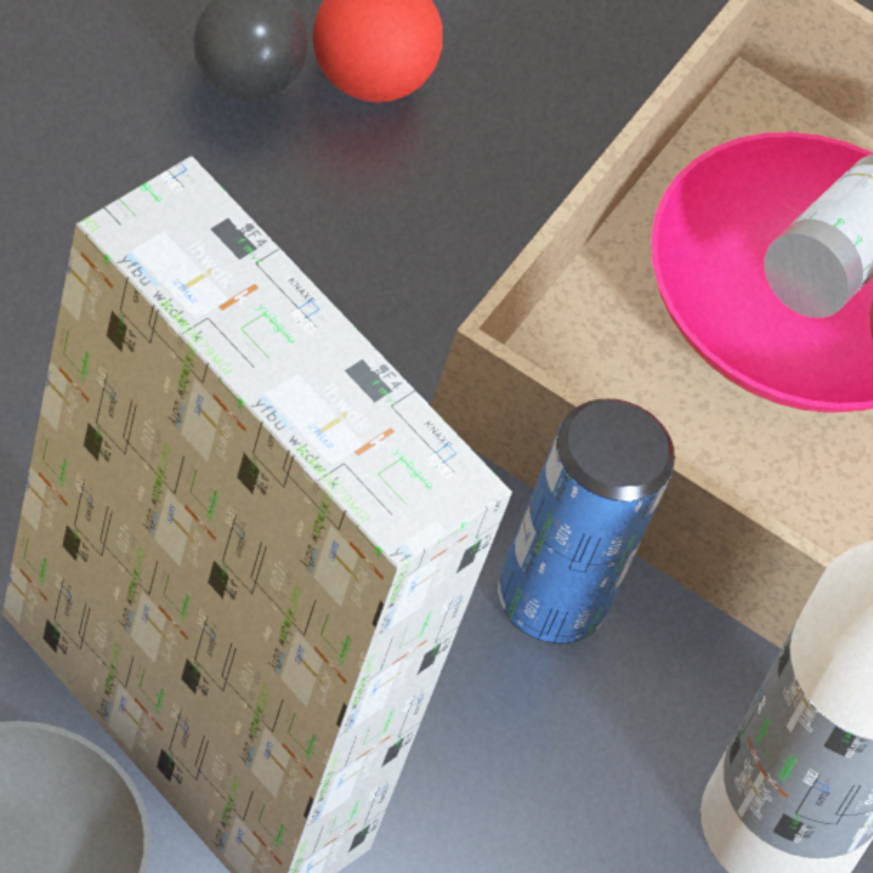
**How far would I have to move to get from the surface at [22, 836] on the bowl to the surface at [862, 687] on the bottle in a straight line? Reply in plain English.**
Approximately 0.37 m.

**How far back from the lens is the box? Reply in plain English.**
I'd say 1.47 m.

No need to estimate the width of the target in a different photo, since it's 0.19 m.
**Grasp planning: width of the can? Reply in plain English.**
I'd put it at 0.05 m.

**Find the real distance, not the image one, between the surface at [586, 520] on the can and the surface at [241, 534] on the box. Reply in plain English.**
I get 0.23 m.

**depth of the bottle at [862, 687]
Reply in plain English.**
Approximately 1.54 m.

